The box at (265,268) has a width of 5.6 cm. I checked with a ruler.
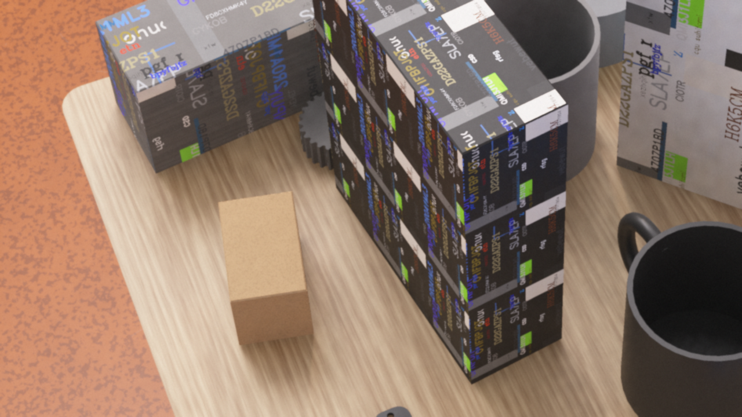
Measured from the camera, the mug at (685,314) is 150.3 cm away.
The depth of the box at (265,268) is 148.4 cm.
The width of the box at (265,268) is 5.6 cm.
